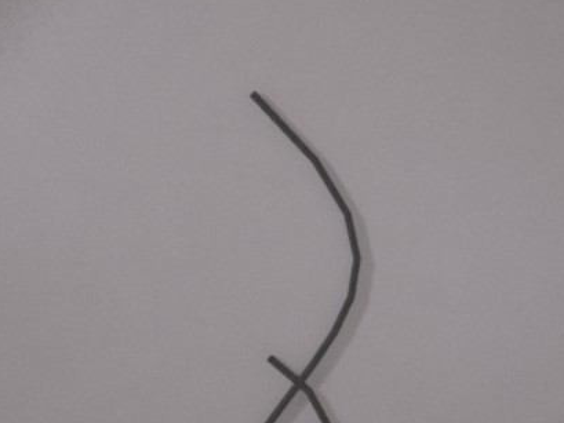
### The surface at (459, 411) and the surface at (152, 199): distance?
21 centimeters

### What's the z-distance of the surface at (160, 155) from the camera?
37.8 centimeters

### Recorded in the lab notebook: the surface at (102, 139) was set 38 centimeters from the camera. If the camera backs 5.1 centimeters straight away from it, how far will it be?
43.1 centimeters

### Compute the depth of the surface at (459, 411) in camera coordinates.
36.7 centimeters

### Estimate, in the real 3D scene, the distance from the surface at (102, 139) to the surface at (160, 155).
3.3 centimeters

